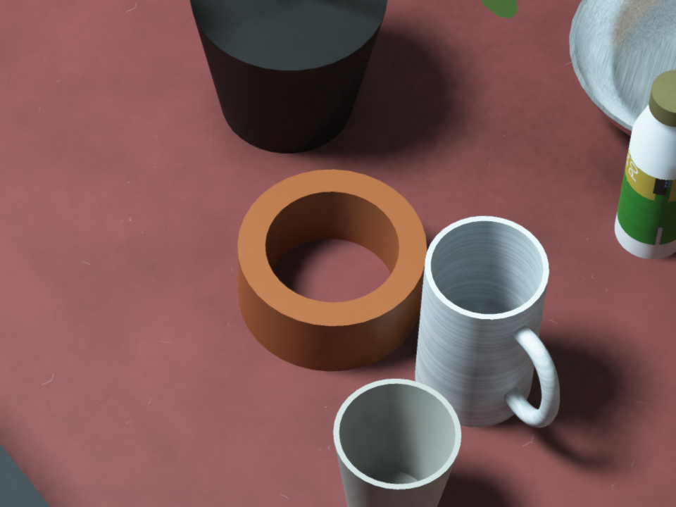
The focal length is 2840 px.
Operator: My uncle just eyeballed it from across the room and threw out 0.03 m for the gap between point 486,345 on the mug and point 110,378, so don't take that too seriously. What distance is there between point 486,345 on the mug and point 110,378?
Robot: about 0.23 m
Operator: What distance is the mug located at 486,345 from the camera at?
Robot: about 1.53 m
